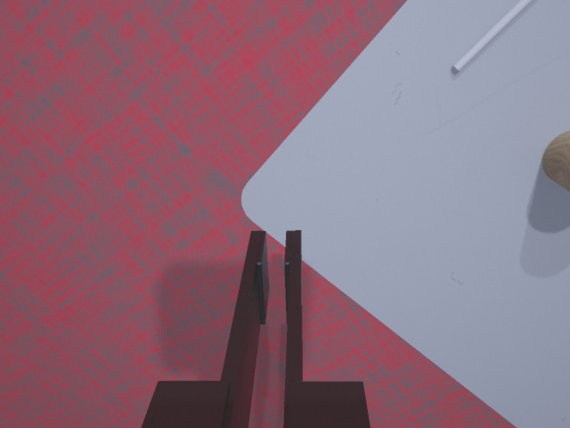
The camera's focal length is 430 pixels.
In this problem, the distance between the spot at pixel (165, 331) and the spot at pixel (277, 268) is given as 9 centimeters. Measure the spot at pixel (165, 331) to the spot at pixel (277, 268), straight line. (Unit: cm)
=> 9cm.
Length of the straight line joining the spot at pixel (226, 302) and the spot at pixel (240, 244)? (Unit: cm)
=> Around 4.3cm.
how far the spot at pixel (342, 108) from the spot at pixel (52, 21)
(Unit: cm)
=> Around 14.8cm.
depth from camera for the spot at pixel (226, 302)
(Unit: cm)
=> Around 27.4cm.
